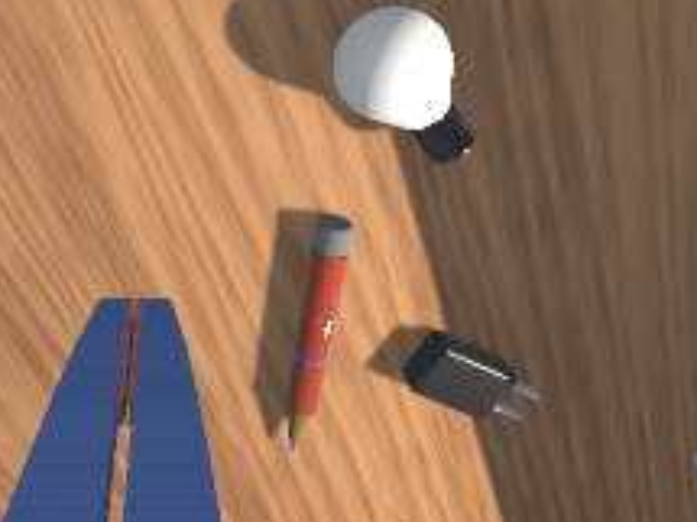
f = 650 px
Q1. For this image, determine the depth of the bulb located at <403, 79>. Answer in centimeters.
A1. 20 centimetres.

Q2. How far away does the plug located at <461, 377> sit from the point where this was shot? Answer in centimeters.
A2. 30 centimetres.

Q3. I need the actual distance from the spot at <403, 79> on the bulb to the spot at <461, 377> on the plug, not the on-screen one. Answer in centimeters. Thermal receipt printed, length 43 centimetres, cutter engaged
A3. 15 centimetres.

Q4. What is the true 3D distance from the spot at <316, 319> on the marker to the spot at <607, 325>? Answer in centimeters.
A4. 13 centimetres.

